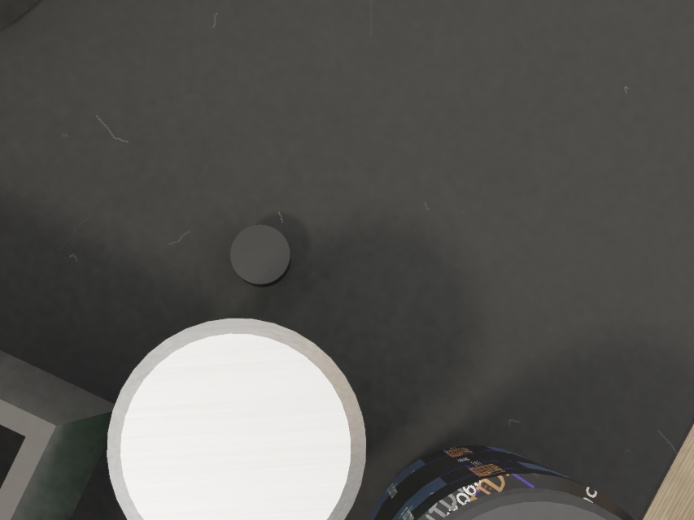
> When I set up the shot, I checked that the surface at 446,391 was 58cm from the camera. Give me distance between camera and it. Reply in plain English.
58cm.
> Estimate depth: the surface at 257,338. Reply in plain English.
That's 43cm.
